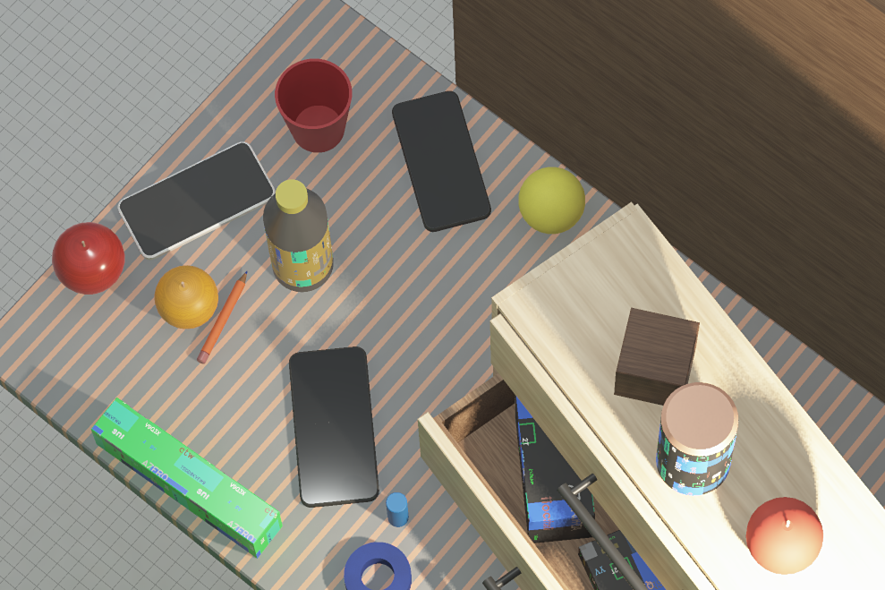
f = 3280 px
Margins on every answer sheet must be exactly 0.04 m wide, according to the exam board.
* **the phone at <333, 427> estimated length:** 0.16 m
